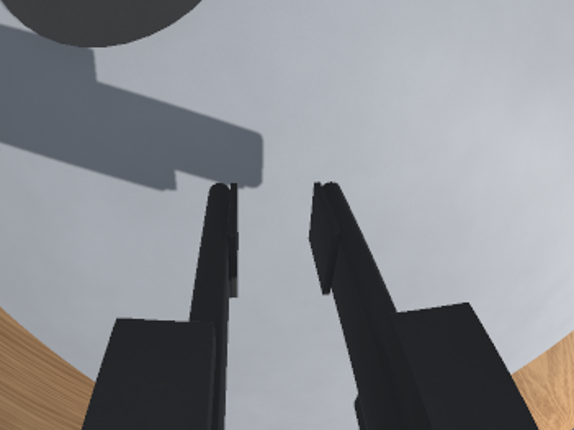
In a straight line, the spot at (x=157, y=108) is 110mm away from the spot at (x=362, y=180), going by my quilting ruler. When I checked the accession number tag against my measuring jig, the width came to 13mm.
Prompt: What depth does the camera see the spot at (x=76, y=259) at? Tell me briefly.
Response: 196mm.

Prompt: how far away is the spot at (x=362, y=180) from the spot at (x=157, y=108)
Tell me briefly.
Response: No need to estimate: it's 110mm.

